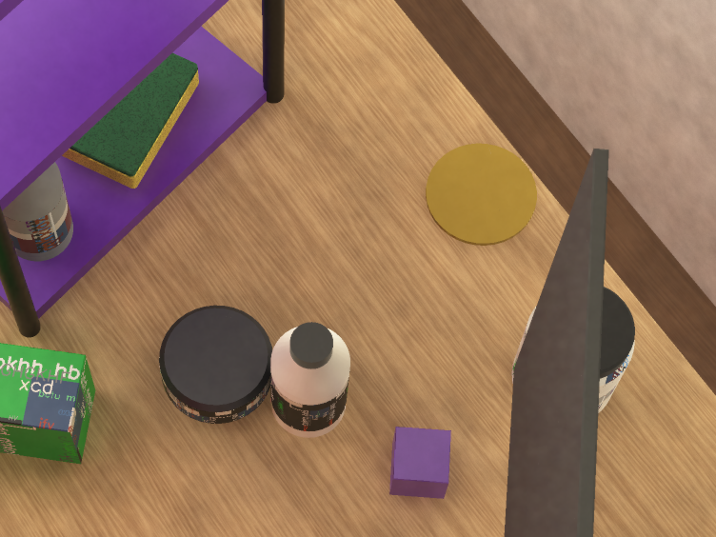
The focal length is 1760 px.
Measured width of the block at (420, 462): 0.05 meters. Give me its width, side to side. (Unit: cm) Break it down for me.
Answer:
Physical span = 5.0 cm (given)
No estimate is needed, so the answer is 5.0 cm.
